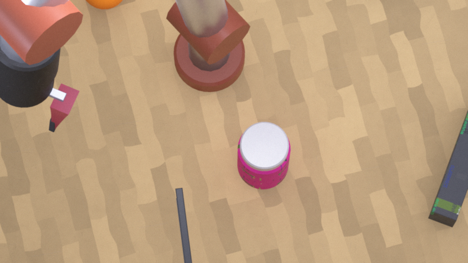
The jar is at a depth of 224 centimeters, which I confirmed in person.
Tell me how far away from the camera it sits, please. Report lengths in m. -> 2.24 m
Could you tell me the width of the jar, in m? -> approx. 0.07 m
